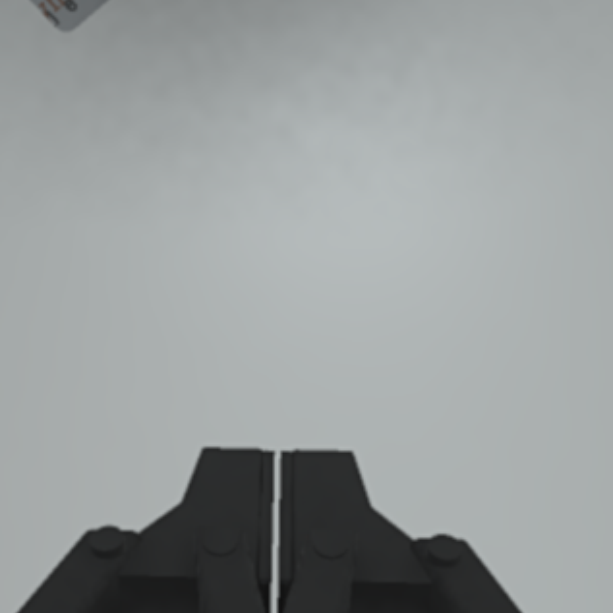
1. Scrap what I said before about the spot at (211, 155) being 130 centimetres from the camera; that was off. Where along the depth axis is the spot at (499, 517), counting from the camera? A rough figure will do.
30 centimetres
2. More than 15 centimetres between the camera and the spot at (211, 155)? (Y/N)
Y
